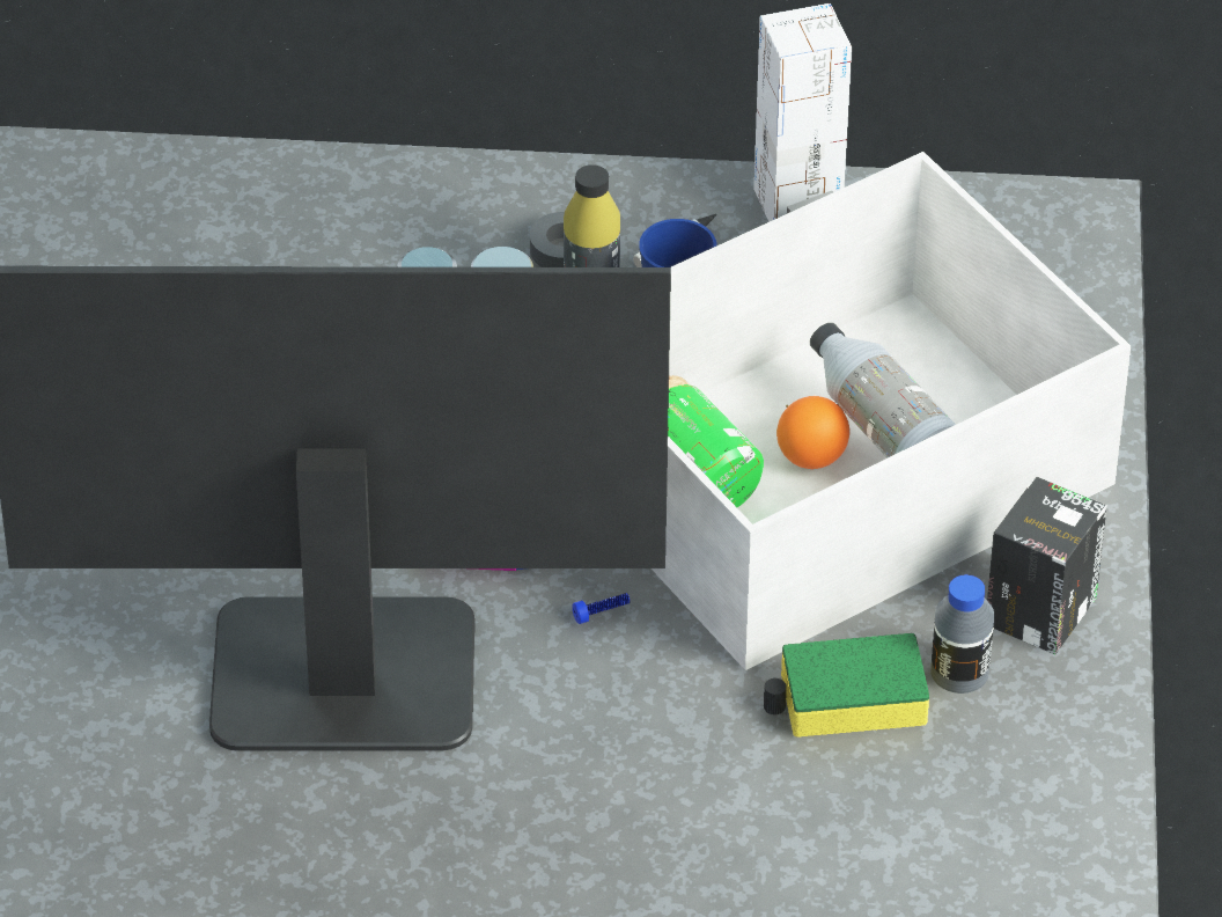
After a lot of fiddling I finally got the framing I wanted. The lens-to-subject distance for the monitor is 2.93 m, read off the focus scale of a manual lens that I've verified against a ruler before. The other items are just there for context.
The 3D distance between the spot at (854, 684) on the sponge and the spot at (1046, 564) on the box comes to 0.15 m.
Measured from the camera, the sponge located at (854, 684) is 3.06 m away.
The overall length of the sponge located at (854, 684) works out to 0.09 m.
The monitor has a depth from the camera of 2.93 m.
